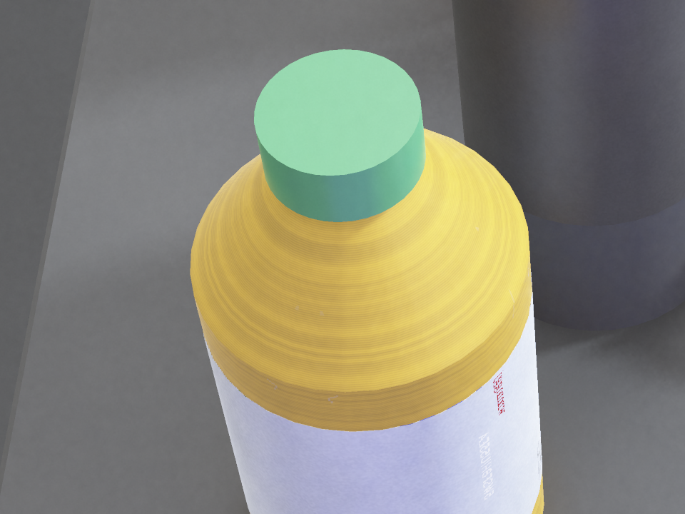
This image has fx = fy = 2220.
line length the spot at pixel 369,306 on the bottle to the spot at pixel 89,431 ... 13.8cm
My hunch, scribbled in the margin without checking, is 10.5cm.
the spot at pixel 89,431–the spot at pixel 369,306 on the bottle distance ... 13.8cm
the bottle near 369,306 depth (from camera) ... 40.4cm
